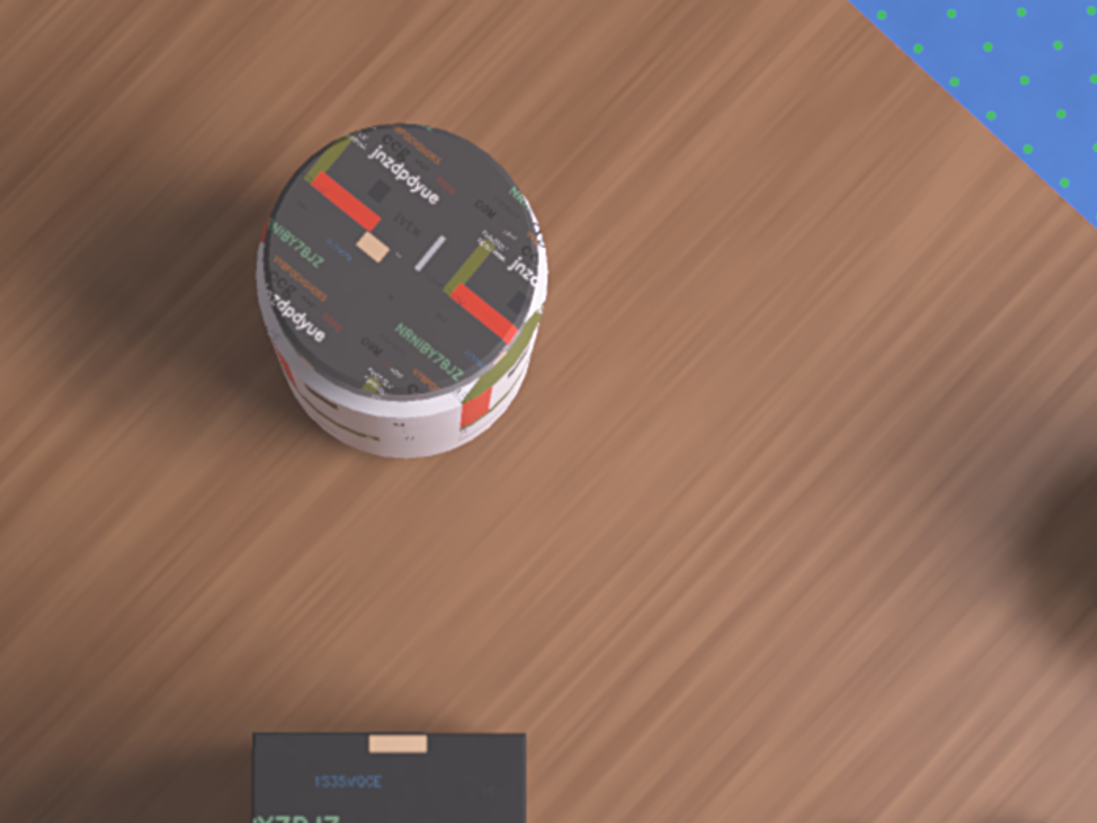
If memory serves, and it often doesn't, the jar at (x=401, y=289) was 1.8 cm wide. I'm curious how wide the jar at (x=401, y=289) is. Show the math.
Distance: about 56.1 cm
Endpoints: (259, 254), (538, 324)
Apparent size = sqrt((538 - 259)^2 + (324 - 254)^2) = 288 px
Focal length: about 1930 px
Physical size = distance * apparent size / focal length = 56.1 * 288 / 1930 = 8.4 cm
